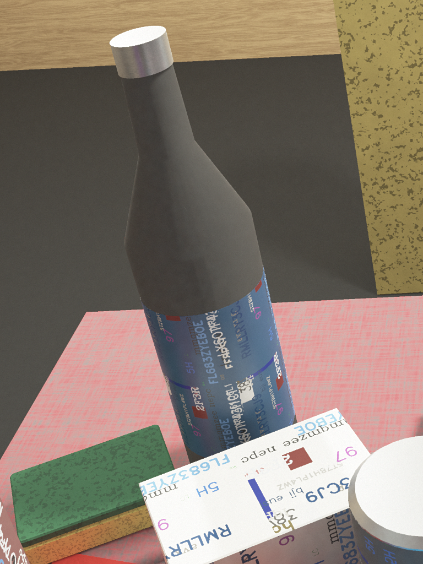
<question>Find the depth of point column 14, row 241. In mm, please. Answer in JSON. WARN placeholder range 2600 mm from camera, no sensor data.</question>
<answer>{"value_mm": 2967}</answer>
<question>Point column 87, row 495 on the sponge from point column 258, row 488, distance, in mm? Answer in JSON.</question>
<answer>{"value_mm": 138}</answer>
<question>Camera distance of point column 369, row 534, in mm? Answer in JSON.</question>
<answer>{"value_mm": 440}</answer>
